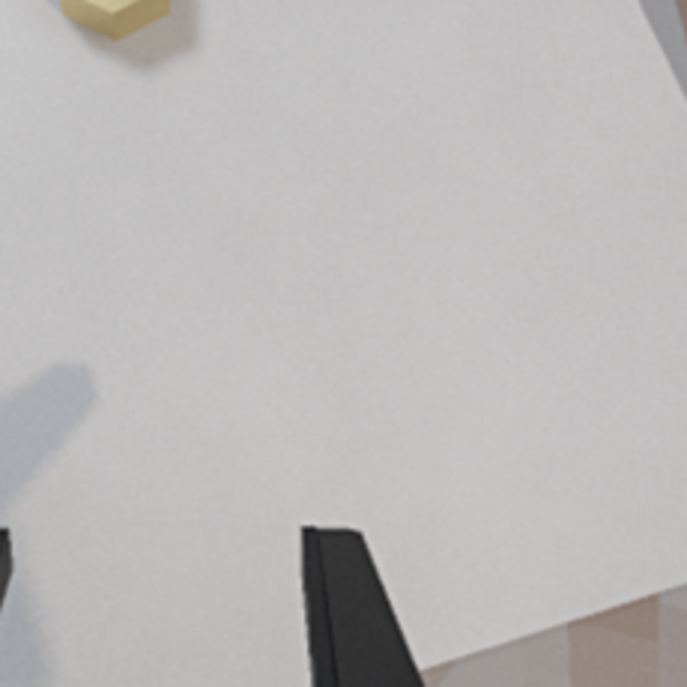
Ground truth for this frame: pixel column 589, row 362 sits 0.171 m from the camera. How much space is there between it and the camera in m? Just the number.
0.171
